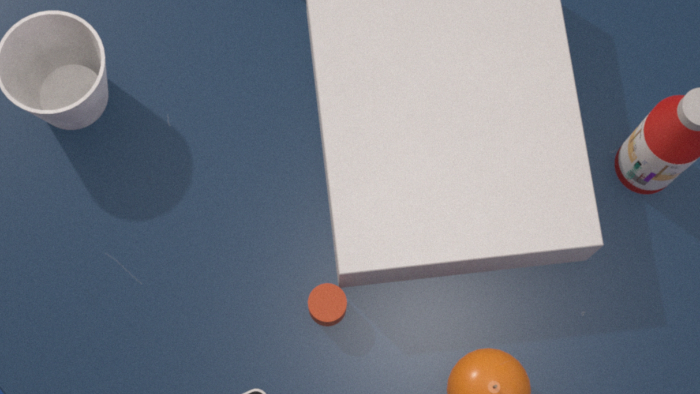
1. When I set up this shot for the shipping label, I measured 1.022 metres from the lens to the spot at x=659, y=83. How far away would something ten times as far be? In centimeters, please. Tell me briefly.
It works out to 1022 centimeters.
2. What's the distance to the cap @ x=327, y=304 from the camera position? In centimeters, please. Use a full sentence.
Seen from the camera, the cap @ x=327, y=304 lies at a depth of 93.9 centimeters.
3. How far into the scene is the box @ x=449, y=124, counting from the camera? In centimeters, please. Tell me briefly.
The camera is separated from the box @ x=449, y=124 by 94 centimeters.
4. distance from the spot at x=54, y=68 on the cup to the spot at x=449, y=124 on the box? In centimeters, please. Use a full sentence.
Measured point to point, the spot at x=54, y=68 on the cup and the spot at x=449, y=124 on the box are 35.9 centimeters apart.
